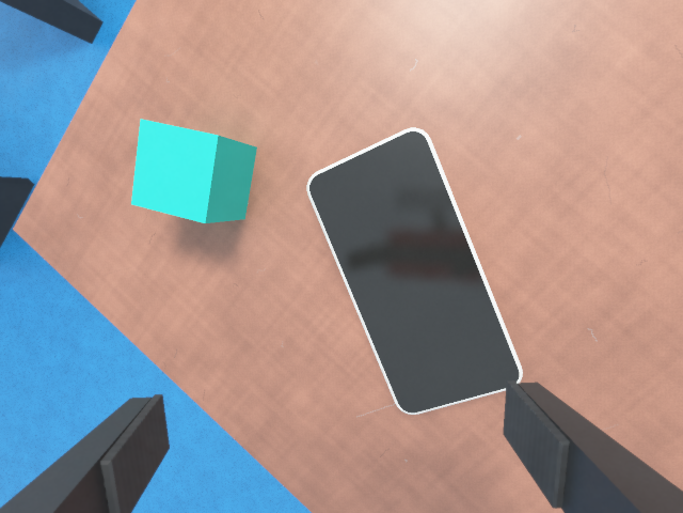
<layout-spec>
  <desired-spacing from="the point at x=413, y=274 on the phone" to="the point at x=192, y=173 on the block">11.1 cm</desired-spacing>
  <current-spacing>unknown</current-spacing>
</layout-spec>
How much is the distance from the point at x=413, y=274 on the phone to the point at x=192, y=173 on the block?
12.3 cm

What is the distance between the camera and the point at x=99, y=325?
143.5 cm

